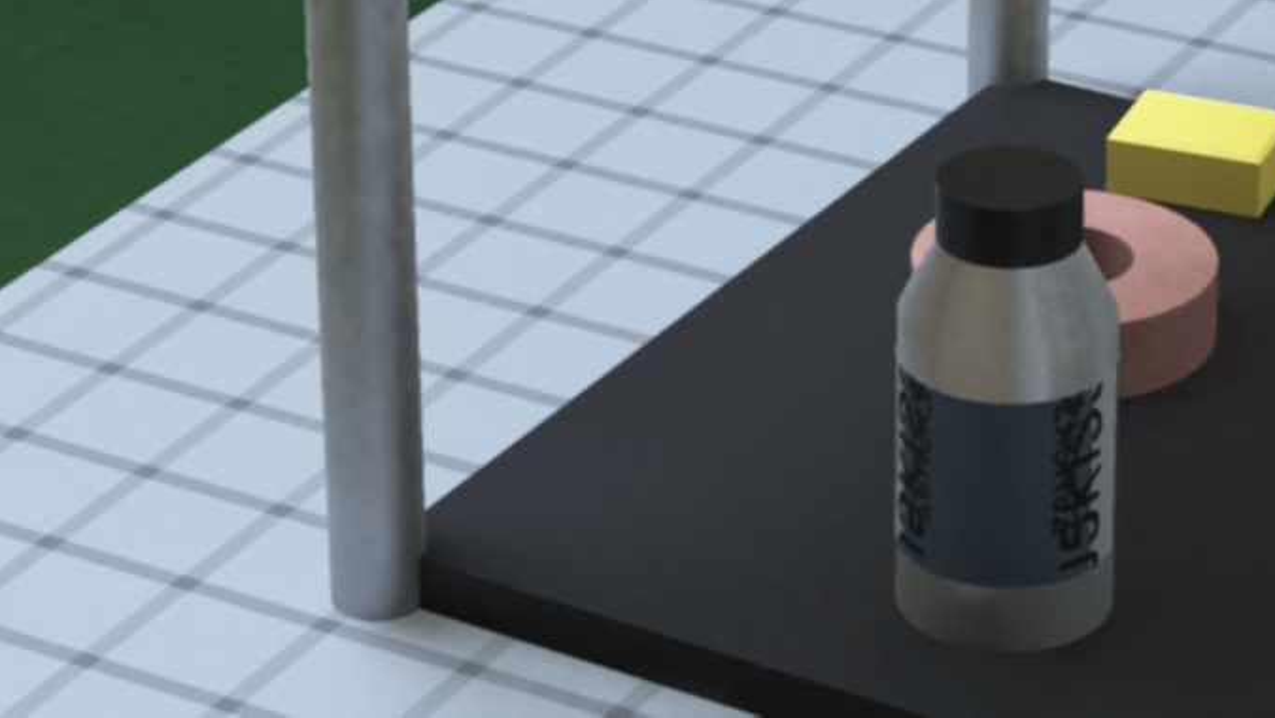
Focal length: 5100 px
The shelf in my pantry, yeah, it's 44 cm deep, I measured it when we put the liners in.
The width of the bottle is 4.5 cm.
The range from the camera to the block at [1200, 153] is 122.2 cm.
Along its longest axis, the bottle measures 10.4 cm.
